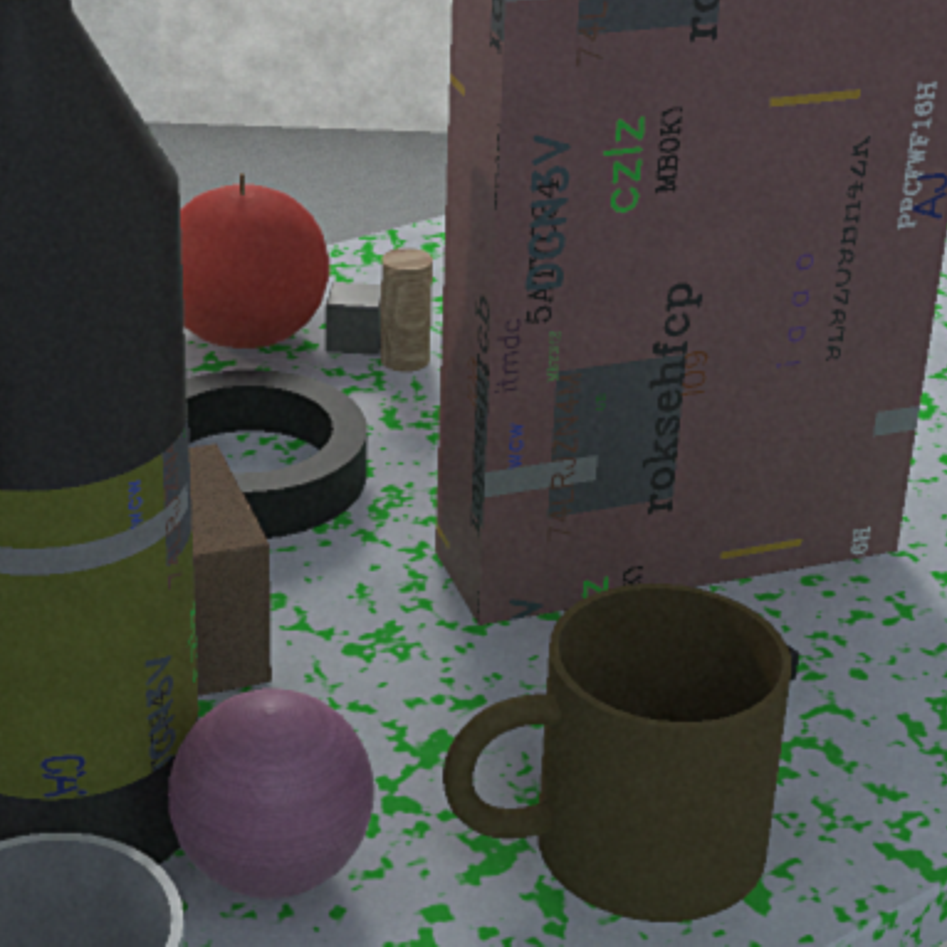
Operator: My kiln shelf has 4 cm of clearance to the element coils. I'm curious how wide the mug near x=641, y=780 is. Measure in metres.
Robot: I'd put it at 0.089 m.
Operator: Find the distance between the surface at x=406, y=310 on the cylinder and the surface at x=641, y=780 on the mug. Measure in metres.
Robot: Straight line: 0.378 m.
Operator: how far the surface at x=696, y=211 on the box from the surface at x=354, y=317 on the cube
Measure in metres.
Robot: Straight line: 0.283 m.
